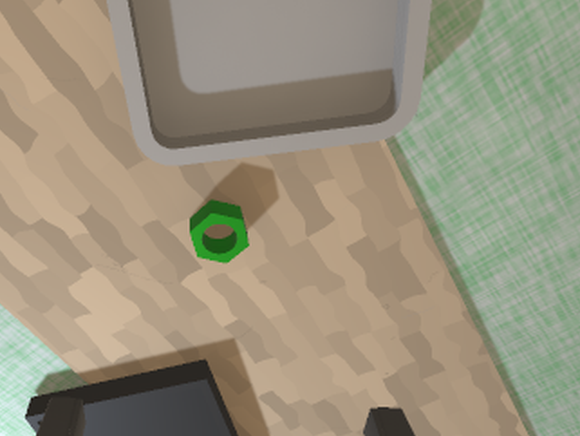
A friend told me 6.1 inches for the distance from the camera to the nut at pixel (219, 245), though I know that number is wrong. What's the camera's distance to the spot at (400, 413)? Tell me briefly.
5.8 inches from the camera.
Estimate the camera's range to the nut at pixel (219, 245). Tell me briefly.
Roughly 10.2 inches from the viewpoint.
